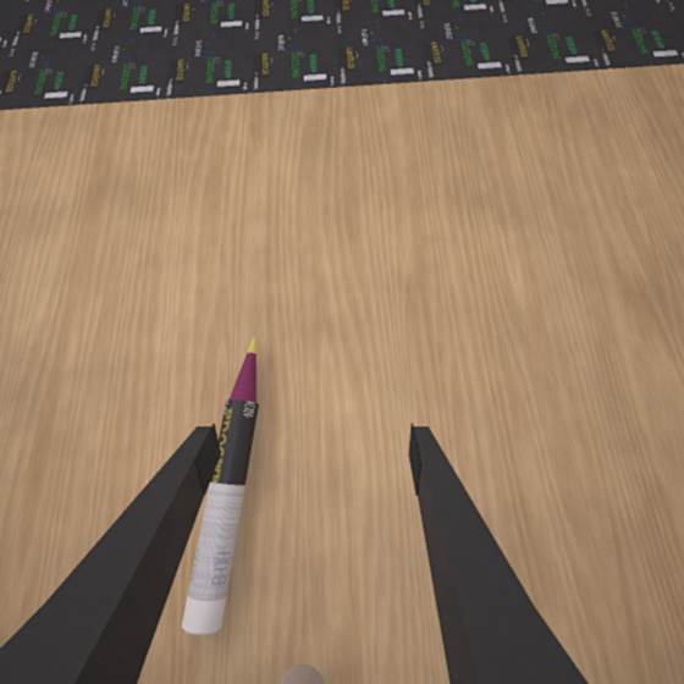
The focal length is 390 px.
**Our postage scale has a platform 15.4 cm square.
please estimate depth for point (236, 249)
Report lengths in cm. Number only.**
26.7

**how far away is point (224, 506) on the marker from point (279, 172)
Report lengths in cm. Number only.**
22.5

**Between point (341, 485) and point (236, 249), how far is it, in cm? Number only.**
16.6

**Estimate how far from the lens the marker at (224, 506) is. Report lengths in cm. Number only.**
19.8

